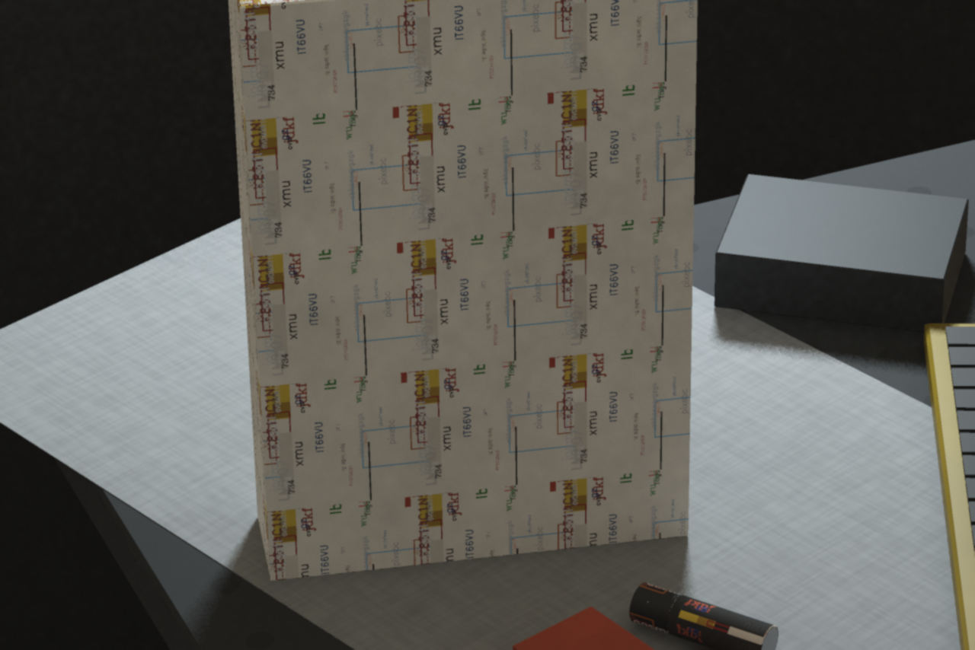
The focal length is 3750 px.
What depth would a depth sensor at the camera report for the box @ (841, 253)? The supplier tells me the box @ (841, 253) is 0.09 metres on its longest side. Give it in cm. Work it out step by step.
Actual span ≈ 9.0 cm, as given
Edge pixels: (721, 240), (960, 267)
Apparent span = √((960 − 721)² + (267 − 240)²) = 241 px
Depth = focal length × actual span / apparent span = 3750 × 9.0 / 241 = 140.0 cm
